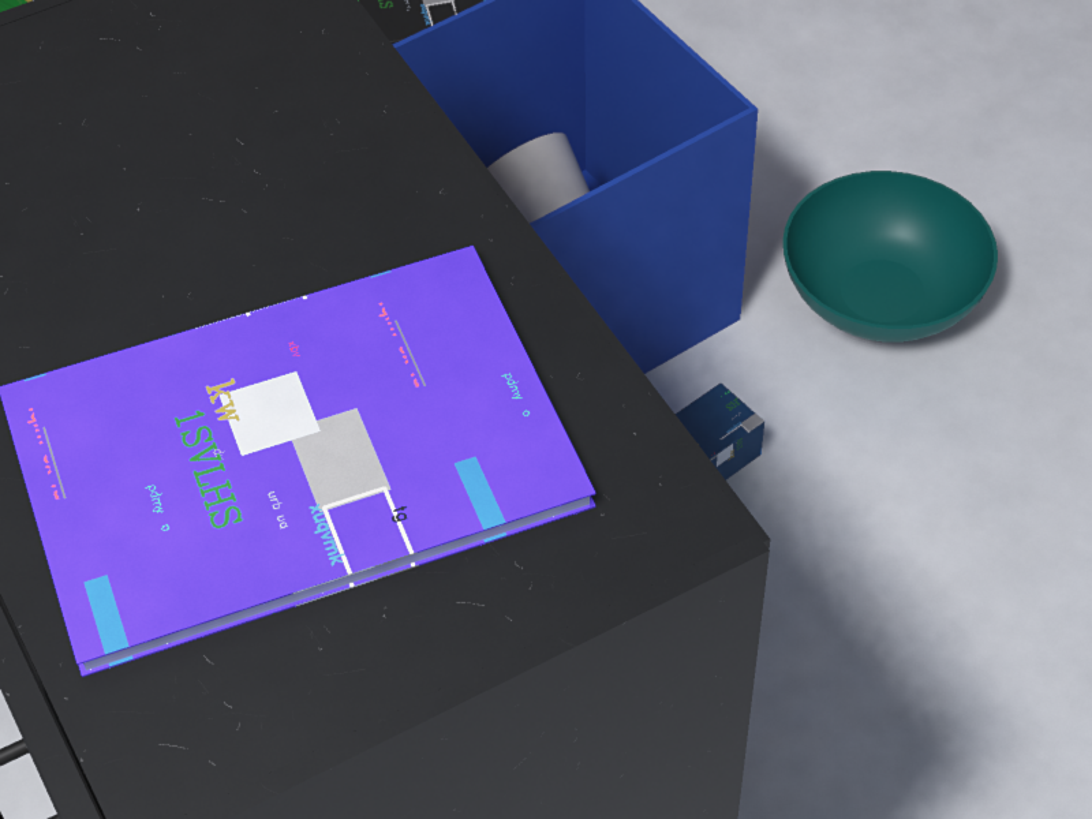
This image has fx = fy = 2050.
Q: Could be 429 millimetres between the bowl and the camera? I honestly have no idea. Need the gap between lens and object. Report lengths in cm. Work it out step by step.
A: Real span ≈ 15.8 cm
Opposite edges: (784, 256), (997, 256)
Apparent span = 997 - 784 = 213 px
Distance from the camera = focal length × real span / apparent span = 2050 × 15.8 / 213 = 152.1 cm
